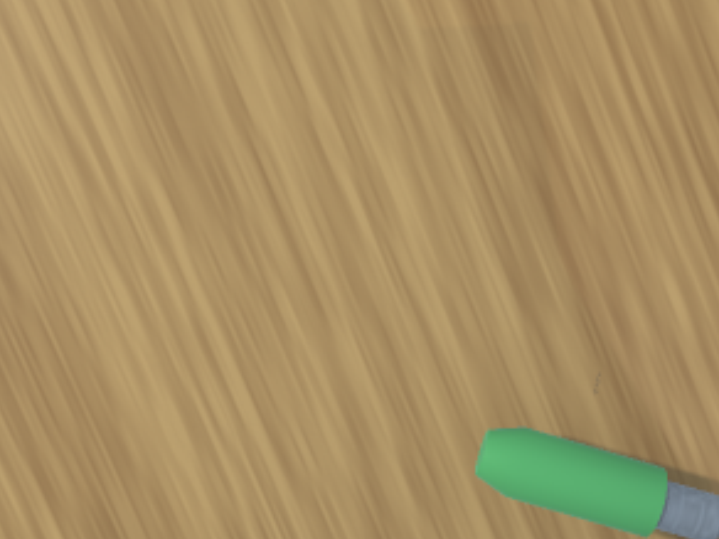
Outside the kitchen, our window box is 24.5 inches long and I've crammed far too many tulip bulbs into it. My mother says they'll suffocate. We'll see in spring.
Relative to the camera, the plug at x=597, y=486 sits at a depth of 6.8 inches.
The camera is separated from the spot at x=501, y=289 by 7.4 inches.
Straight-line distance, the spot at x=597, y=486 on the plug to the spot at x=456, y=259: 2.1 inches.
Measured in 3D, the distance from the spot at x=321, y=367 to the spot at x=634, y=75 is 3.4 inches.
